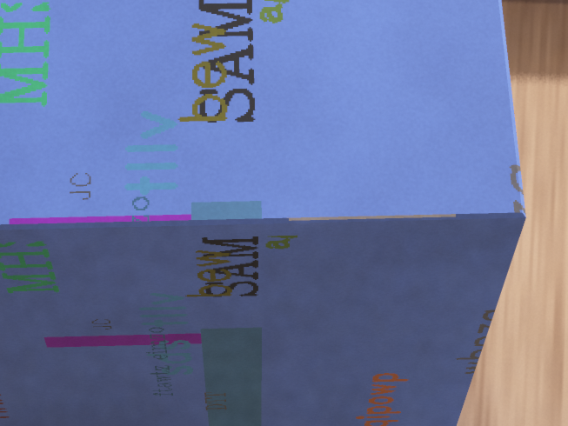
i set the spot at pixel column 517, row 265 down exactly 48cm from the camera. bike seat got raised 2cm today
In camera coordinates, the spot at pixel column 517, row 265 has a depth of 48cm.
